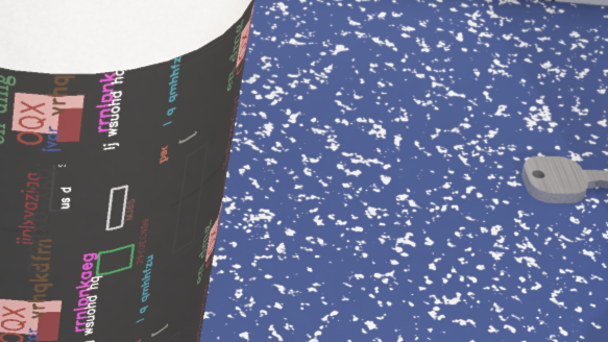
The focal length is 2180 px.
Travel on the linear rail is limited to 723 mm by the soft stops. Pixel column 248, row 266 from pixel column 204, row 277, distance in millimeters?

about 136 mm

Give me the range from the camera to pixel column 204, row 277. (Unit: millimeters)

about 482 mm

